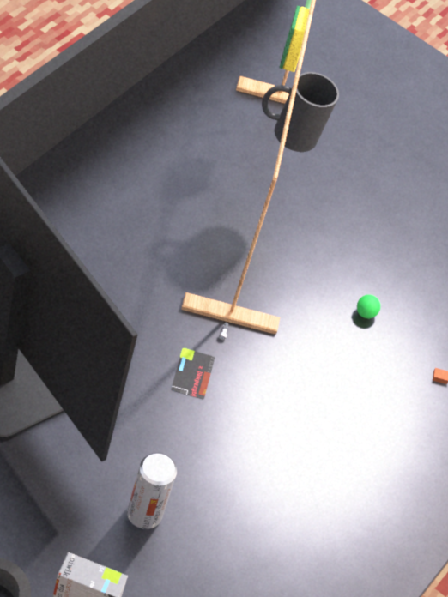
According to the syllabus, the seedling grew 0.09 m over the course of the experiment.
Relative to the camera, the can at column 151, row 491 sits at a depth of 2.21 m.
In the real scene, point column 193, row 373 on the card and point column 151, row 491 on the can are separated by 0.32 m, point to point.
